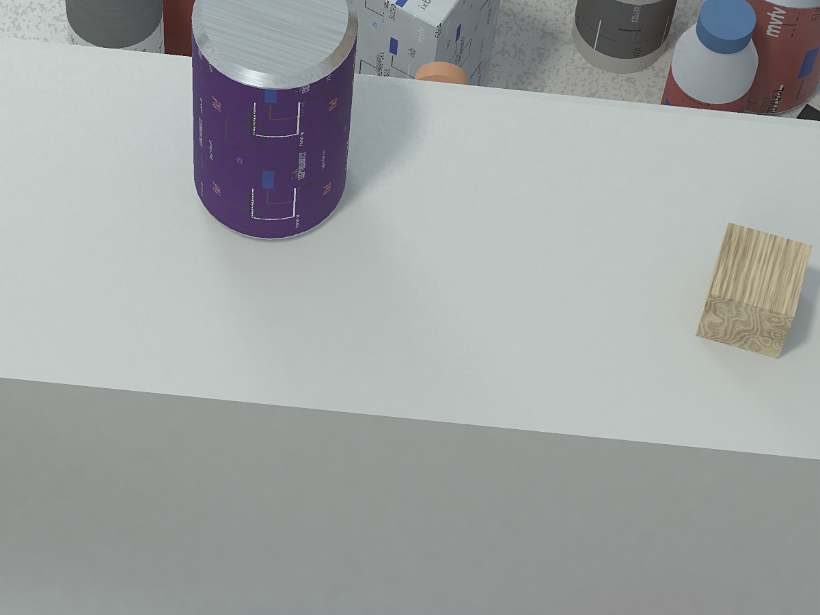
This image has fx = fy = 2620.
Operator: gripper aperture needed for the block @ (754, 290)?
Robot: 37 mm
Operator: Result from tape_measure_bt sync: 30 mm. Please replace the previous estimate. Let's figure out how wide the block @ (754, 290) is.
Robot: 30 mm
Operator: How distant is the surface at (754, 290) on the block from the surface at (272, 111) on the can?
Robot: 175 mm
